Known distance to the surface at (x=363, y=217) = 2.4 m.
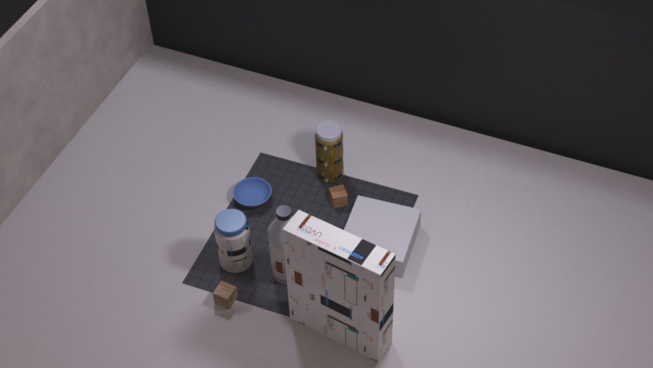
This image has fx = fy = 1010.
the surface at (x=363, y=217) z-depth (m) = 2.4
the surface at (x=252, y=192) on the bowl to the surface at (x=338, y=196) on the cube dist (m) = 0.23
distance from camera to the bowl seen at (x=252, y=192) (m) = 2.54
